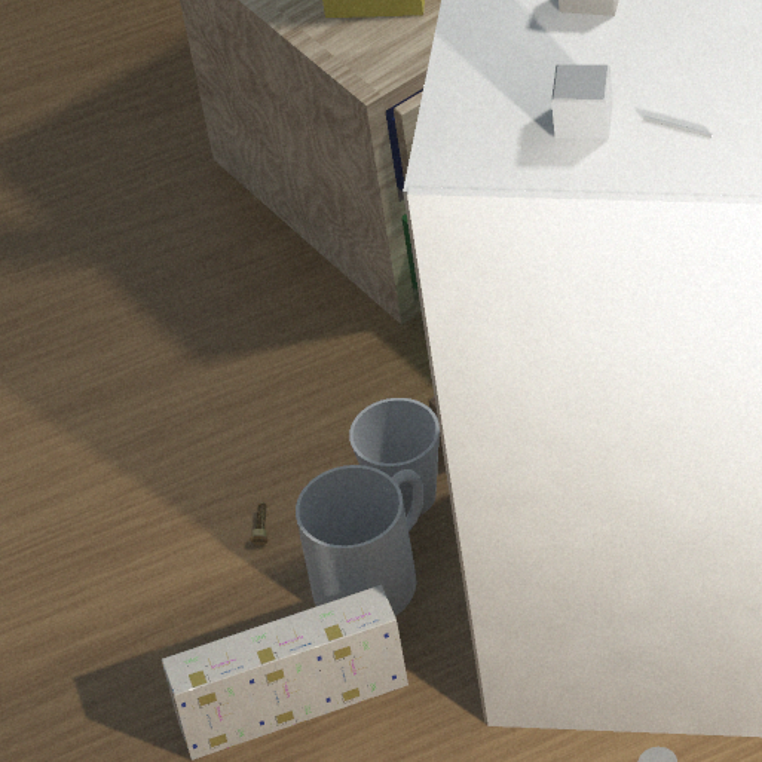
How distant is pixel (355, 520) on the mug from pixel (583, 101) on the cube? 0.69m
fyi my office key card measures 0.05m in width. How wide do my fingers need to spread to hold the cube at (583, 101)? 0.04m
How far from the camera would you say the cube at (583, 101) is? 2.18m
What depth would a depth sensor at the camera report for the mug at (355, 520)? 2.74m
